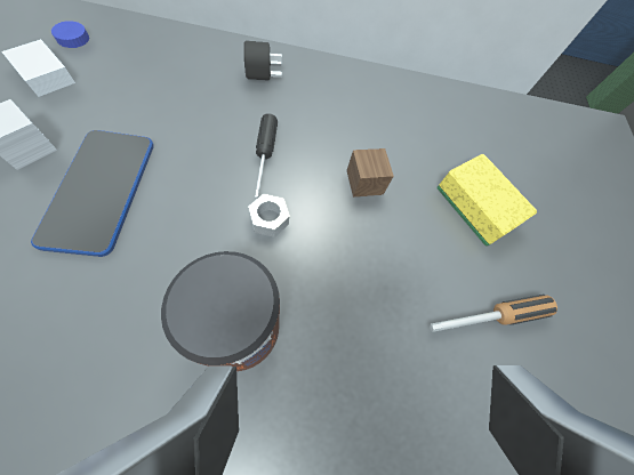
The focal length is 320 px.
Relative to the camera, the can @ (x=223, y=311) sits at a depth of 0.207 meters.
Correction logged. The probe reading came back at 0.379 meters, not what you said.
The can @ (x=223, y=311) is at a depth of 0.379 meters.
